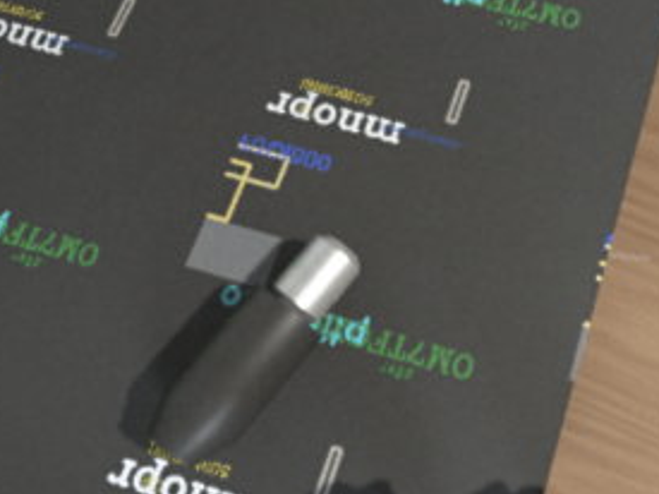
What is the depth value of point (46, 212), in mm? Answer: approx. 163 mm
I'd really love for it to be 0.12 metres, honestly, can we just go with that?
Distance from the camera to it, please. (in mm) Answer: approx. 163 mm
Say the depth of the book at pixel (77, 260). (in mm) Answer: approx. 158 mm
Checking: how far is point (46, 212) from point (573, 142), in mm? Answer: approx. 102 mm
